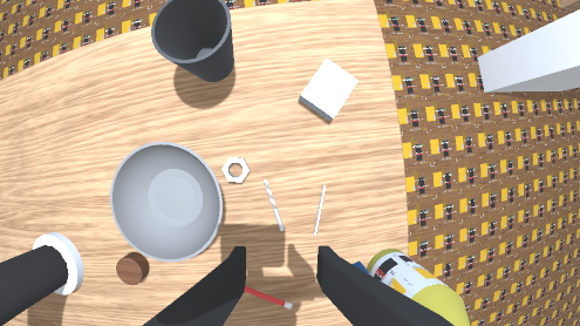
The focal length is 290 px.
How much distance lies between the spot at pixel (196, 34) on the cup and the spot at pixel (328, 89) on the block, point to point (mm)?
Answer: I'd say 152 millimeters.
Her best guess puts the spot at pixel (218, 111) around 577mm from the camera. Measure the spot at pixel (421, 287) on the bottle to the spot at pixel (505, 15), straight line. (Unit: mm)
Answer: About 1872 millimeters, straight-line.
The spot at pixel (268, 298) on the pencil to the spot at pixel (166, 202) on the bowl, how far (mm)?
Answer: ~164 millimeters
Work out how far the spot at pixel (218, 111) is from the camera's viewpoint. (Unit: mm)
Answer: Around 316 millimeters.
